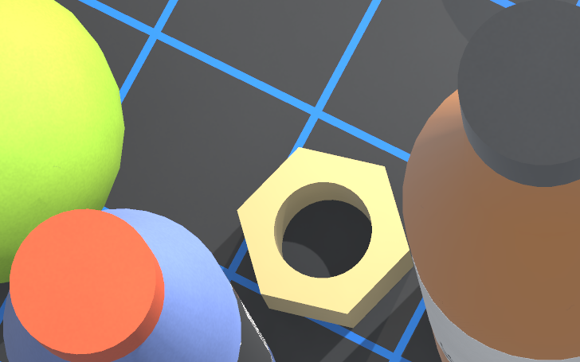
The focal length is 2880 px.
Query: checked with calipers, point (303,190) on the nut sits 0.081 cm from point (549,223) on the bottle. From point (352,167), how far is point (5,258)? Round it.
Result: 9 cm
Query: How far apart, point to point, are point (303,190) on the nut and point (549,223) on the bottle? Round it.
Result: Roughly 19 cm. The 0.081 cm figure must have the wrong number or unit.
